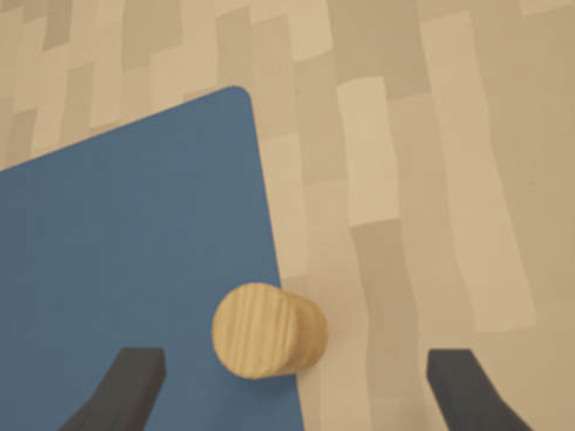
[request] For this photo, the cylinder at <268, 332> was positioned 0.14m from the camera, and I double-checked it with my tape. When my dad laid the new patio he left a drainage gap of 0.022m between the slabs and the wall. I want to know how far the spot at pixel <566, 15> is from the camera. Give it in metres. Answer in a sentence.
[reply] The spot at pixel <566, 15> sits 0.173m from the camera.
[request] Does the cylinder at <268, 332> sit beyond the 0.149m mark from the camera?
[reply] no
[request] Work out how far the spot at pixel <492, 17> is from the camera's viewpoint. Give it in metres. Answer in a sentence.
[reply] The depth of the spot at pixel <492, 17> is 0.182m.
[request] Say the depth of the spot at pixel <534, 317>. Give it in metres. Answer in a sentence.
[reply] The distance from the camera to the spot at pixel <534, 317> is 0.151m.
